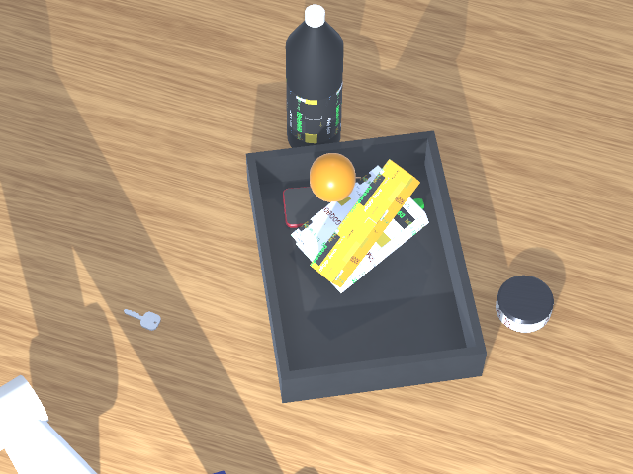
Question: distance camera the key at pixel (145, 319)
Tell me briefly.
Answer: I'd estimate 2.35 metres.

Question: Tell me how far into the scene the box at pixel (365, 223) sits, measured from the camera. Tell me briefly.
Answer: Roughly 2.29 metres.

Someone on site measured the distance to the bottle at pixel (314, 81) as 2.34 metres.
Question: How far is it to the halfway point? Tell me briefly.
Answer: That would be 1.17 metres.

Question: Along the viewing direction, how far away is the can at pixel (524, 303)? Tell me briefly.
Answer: The camera is 2.33 metres from the can at pixel (524, 303).

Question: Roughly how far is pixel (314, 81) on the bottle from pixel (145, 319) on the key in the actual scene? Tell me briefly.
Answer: I get 0.44 metres.

